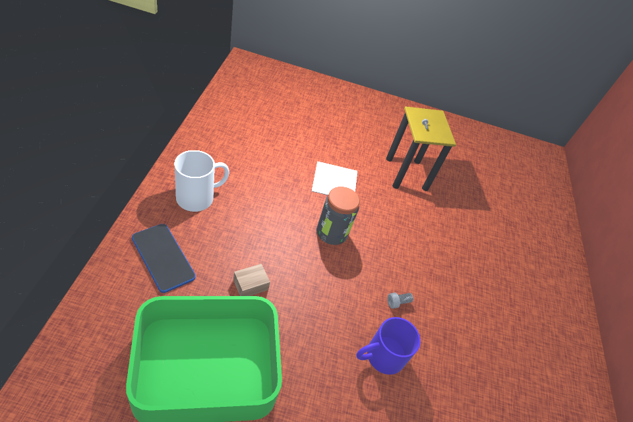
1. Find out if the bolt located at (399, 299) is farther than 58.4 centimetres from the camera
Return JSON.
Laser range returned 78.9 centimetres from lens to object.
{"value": true}
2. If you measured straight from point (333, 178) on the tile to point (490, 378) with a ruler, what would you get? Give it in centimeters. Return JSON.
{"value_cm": 46.1}
